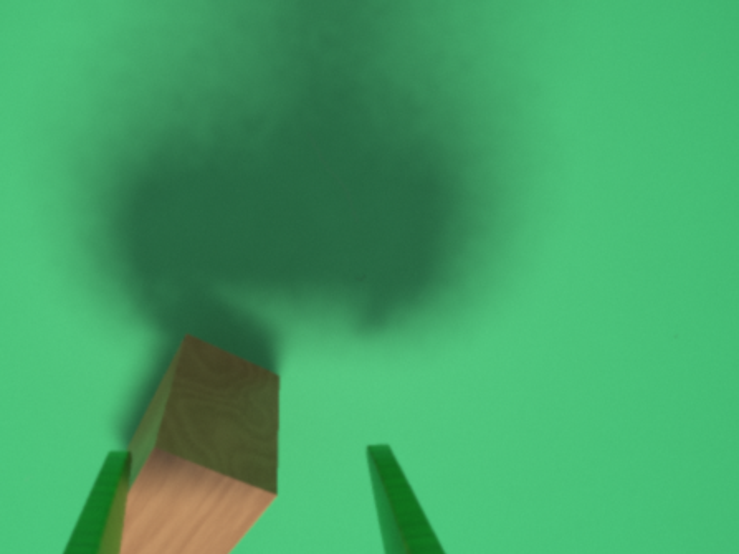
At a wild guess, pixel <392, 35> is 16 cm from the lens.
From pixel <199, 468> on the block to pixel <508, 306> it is 11.9 cm.
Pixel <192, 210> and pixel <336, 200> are 4.5 cm apart.
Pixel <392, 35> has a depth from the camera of 15.5 cm.
